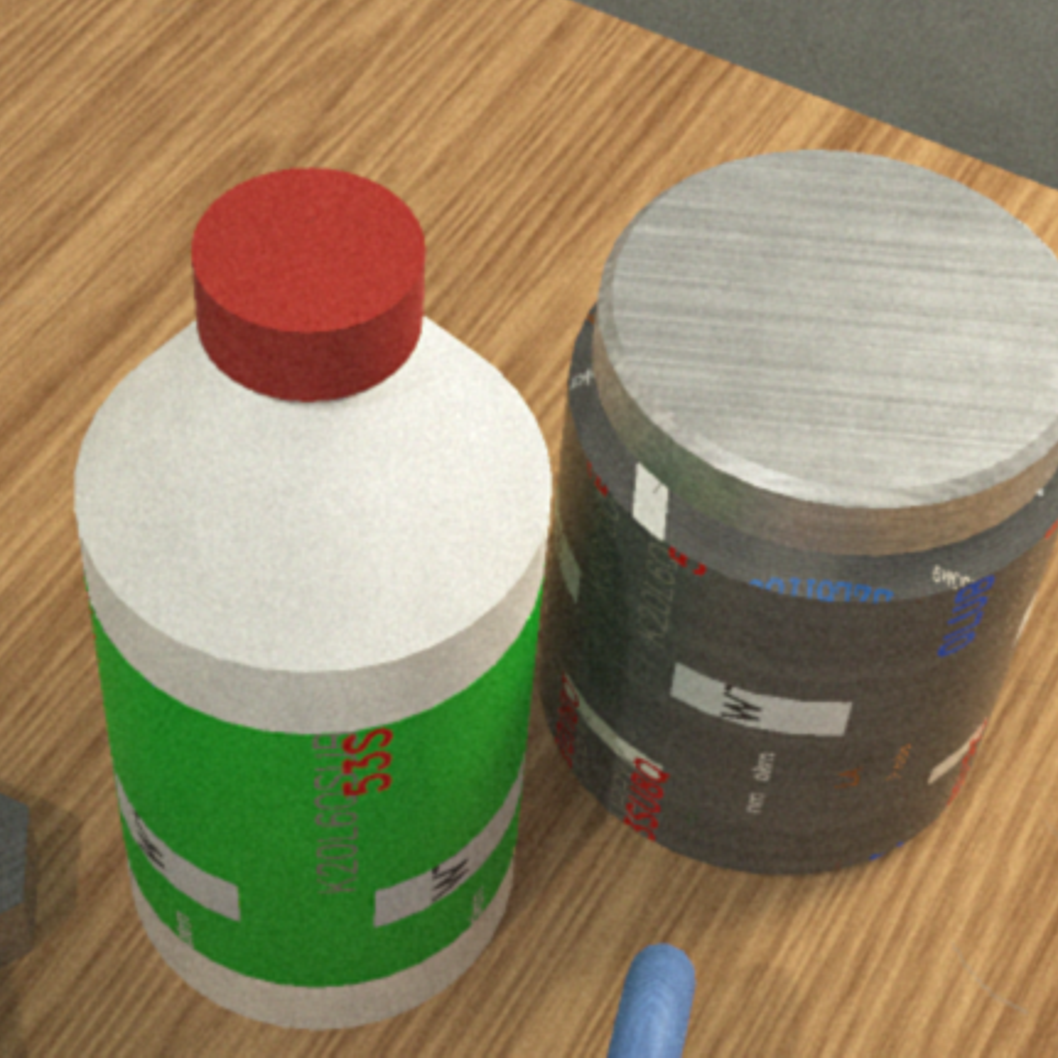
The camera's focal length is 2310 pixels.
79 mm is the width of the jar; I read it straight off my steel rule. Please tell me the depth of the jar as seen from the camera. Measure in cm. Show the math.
True size ≈ 7.9 cm (as stated)
Endpoints: (563, 422), (1034, 597)
Size in pixels = √((1034 − 563)² + (597 − 422)²) = 502 px
Distance from the camera = focal length × true size / size in pixels = 2310 × 7.9 / 502 = 36.4 cm
